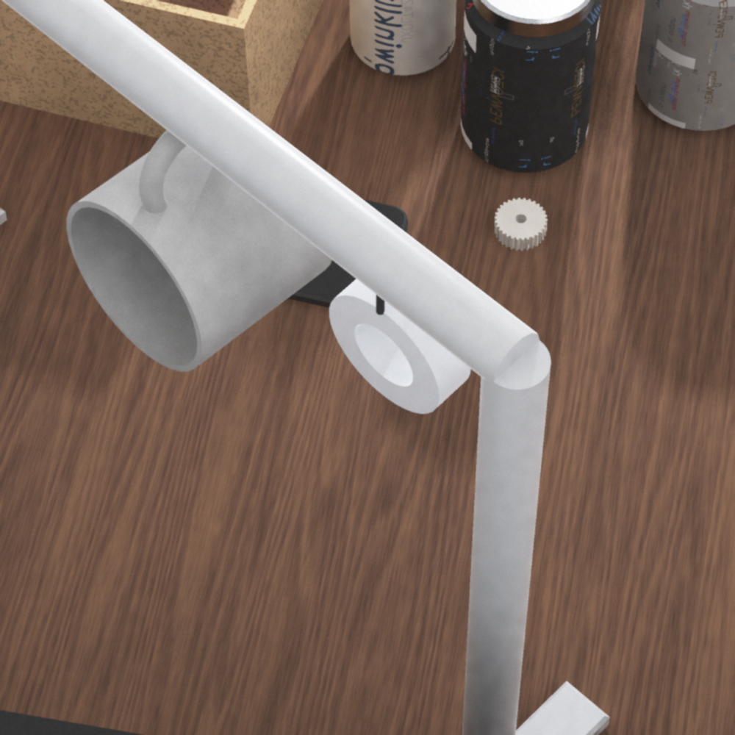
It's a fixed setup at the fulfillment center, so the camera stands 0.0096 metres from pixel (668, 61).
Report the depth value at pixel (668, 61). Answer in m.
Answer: 0.0096 metres can't be right. It looks like about 1.441 metres.
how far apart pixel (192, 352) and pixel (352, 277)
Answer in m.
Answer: Around 0.376 metres.
